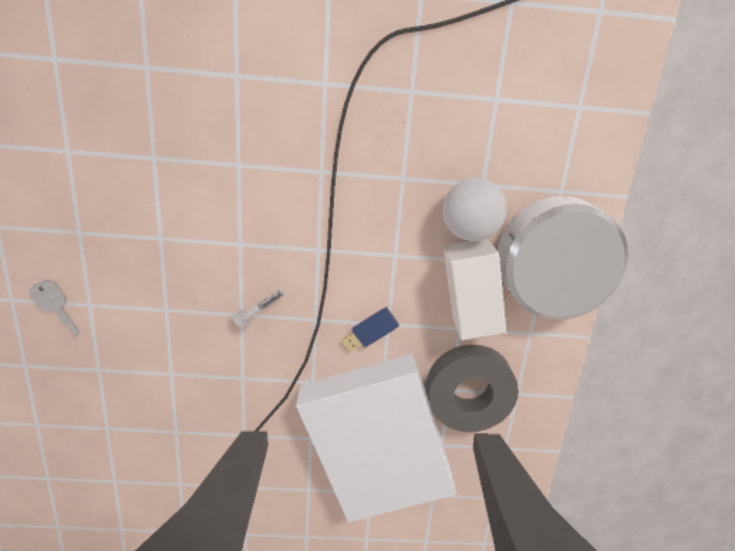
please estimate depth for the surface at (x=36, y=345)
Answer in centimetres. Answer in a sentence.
It's 40.3cm away.
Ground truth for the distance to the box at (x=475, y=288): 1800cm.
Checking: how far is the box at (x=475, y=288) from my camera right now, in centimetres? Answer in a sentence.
That 1800cm doesn't fit this picture. I'd estimate 34.5cm.
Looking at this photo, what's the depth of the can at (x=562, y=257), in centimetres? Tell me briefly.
Somewhere near 34.1cm.
